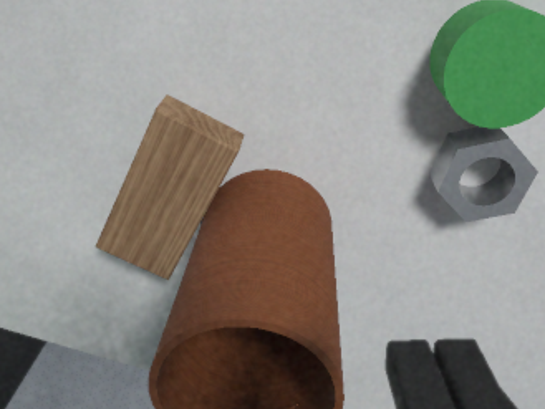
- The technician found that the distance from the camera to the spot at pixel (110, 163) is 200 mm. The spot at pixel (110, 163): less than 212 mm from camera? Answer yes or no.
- yes
